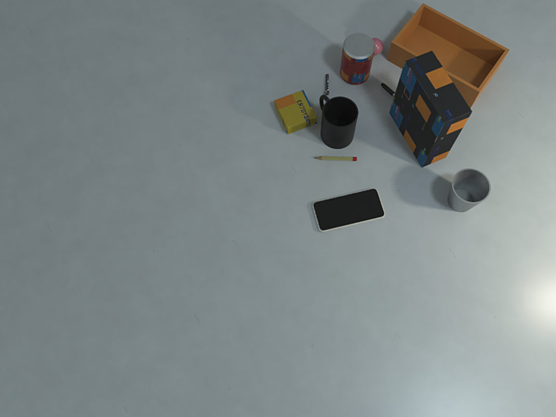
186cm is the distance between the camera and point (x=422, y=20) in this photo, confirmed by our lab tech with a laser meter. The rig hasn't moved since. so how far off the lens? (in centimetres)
186 cm, going by the figure you gave.
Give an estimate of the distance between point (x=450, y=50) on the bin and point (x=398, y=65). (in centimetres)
It comes to 19.7 cm.
